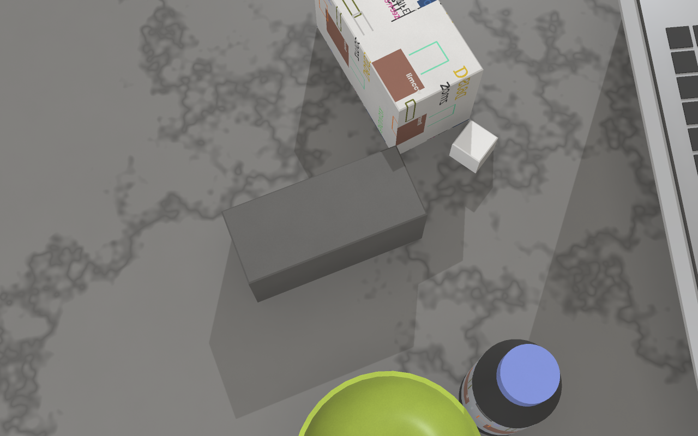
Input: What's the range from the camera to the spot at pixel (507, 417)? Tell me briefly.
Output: 47.1 cm from the camera.
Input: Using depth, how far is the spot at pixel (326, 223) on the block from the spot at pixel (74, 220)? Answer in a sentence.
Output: The distance is about 17.8 cm.
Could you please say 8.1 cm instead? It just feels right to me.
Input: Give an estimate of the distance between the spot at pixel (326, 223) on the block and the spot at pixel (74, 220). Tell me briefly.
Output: roughly 17.8 cm
